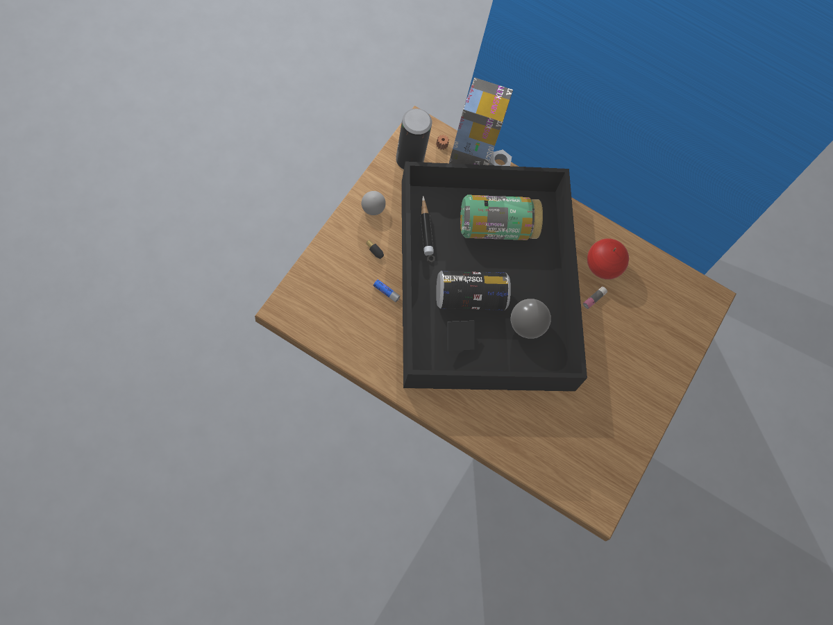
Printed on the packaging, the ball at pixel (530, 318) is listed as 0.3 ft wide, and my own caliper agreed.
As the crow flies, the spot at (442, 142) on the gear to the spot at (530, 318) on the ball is 1.8 ft.
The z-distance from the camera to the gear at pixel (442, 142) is 7.8 ft.
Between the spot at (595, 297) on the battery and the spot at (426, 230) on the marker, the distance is 1.5 ft.
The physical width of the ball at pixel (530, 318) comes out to 0.3 ft.
